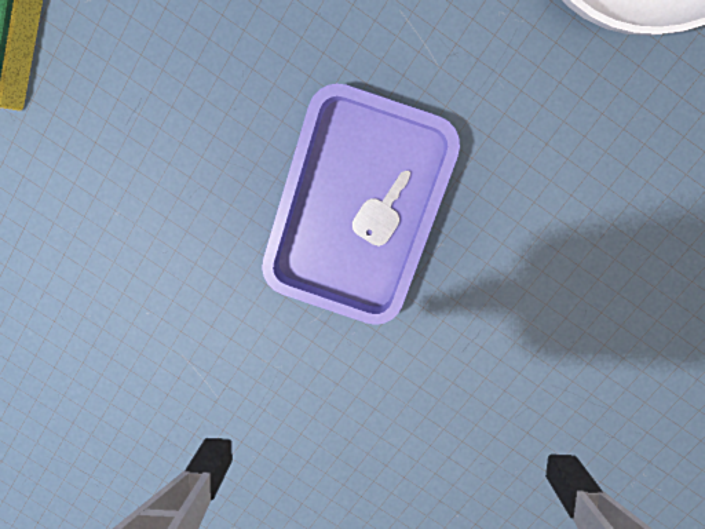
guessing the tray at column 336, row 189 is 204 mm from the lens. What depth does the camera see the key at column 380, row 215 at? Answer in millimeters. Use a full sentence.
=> Along the camera's viewing axis, the key at column 380, row 215 is 276 mm out.
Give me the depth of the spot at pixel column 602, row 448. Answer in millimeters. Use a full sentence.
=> The distance from the camera to the spot at pixel column 602, row 448 is 302 mm.
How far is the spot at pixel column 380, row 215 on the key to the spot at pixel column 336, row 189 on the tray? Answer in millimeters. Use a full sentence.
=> As the crow flies, the spot at pixel column 380, row 215 on the key to the spot at pixel column 336, row 189 on the tray is 32 mm.
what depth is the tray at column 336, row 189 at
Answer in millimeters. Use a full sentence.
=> The camera is separated from the tray at column 336, row 189 by 278 mm.
